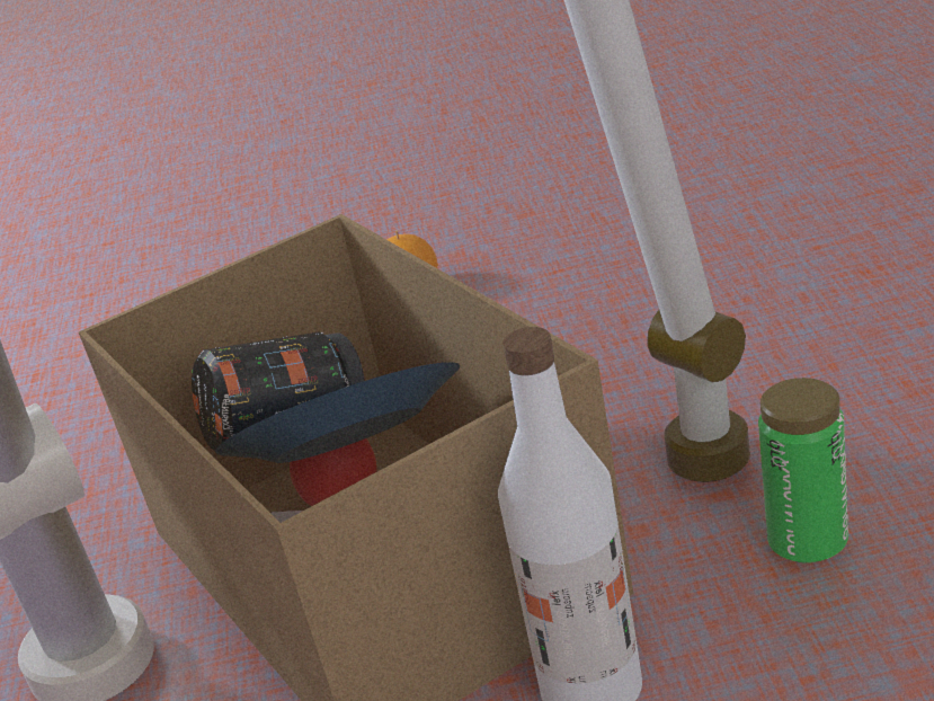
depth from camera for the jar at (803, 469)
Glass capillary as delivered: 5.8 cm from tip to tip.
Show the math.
Physical span ≈ 14.6 cm
Edges: (797, 378), (811, 562)
Span in pixels = √((811 − 797)² + (562 − 378)²) = 185 px
Focal length ≈ 1400 px
Depth = focal length × physical span / span in pixels = 1400 × 14.6 / 185 = 110.5 cm
